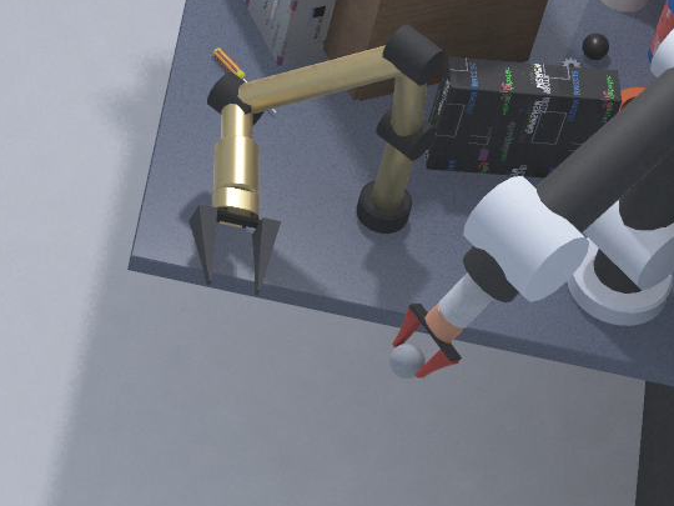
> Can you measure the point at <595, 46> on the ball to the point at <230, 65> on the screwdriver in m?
0.51 meters
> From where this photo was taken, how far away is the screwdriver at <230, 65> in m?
4.58 meters
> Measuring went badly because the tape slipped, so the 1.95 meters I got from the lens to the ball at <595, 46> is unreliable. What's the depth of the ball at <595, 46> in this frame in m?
4.7 meters
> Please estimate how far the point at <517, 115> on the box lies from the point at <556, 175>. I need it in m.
0.39 meters
